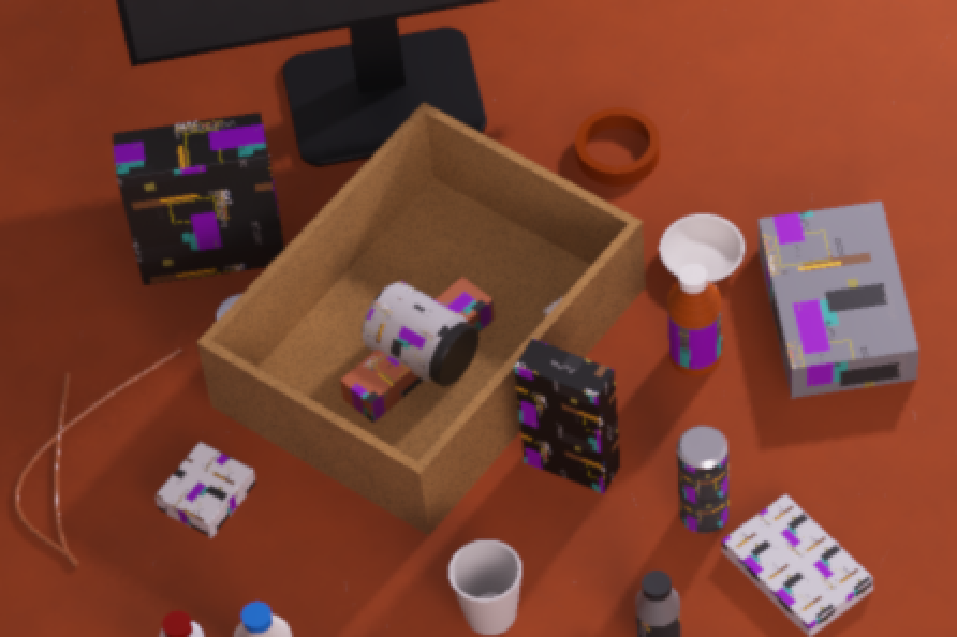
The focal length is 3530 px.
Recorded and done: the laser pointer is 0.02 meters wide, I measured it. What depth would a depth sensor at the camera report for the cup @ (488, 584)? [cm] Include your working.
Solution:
Physical size ≈ 6.5 cm
Edges: (455, 587), (518, 587)
Size in the image = 518 − 455 = 63 px
Depth = focal length × physical size ÷ size in the image = 3530 × 6.5 ÷ 63 = 364.2 cm
